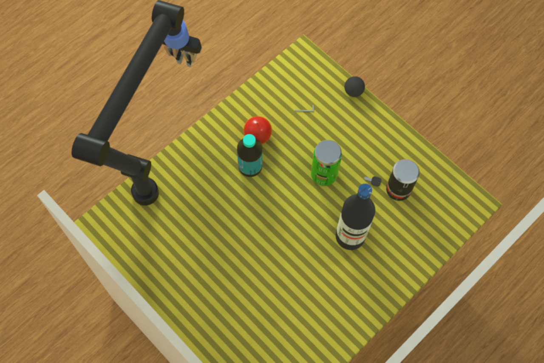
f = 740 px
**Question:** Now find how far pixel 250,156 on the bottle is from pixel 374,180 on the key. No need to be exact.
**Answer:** My estimate is 0.3 meters.

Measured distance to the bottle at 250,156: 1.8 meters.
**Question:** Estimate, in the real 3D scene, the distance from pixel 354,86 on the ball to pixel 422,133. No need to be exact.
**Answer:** Straight line: 0.9 meters.

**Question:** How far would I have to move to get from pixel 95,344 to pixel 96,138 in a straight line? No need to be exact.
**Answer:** It comes to 1.2 meters.

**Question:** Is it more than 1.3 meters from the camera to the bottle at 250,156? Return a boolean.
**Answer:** true

